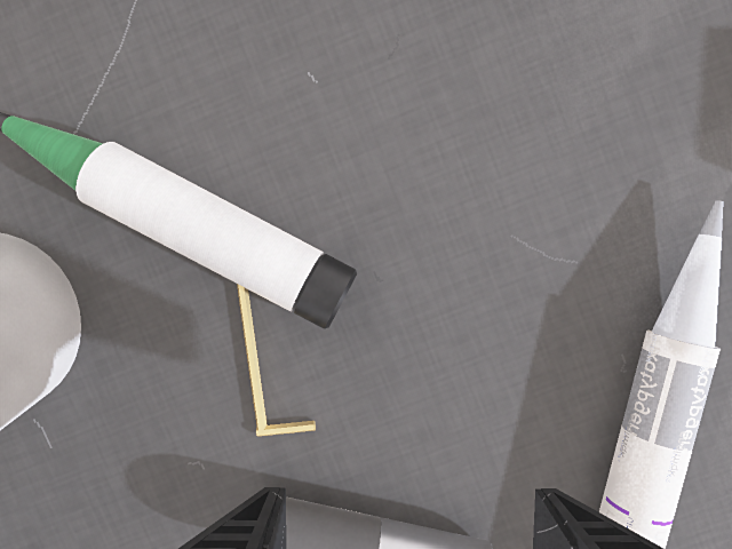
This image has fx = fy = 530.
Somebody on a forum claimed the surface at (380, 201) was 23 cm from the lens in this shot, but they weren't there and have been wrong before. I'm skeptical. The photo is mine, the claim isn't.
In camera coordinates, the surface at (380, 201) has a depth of 15 cm.
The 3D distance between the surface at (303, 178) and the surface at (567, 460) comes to 12 cm.
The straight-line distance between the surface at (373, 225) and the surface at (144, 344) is 8 cm.
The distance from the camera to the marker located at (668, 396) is 14 cm.
